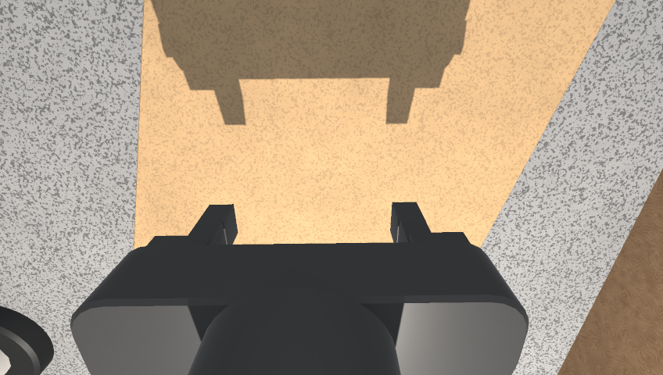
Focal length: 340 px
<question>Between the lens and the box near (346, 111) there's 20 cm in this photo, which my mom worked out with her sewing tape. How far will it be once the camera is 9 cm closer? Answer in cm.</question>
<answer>11 cm.</answer>
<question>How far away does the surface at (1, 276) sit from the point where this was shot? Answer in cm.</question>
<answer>~29.1 cm.</answer>
